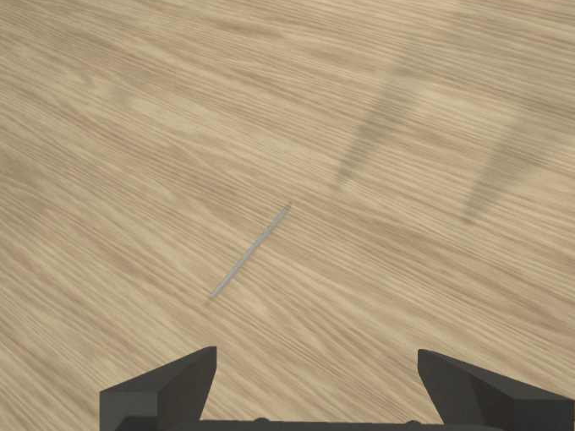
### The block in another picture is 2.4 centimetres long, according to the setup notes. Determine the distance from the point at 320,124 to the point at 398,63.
7.5 centimetres

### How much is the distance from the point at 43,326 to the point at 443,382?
24.8 centimetres

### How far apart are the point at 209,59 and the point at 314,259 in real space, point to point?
19.4 centimetres

